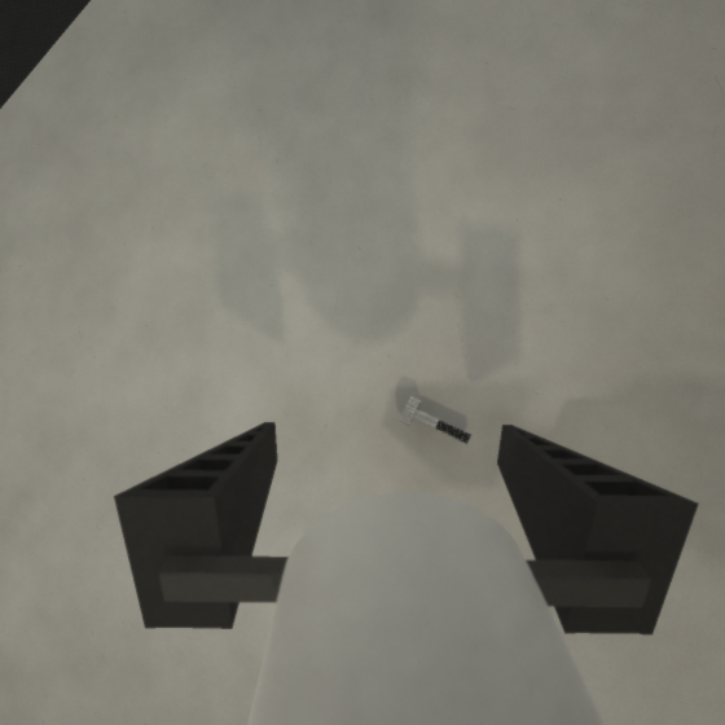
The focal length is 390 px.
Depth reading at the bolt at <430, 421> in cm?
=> Roughly 18.4cm from the viewpoint.
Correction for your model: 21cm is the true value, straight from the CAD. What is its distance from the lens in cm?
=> Based on your figure, 21cm.
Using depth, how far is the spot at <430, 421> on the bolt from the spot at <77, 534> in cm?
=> 25.2cm
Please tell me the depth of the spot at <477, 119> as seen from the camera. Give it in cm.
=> 23.1cm.
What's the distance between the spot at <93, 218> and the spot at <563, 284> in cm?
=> Straight line: 32.1cm.
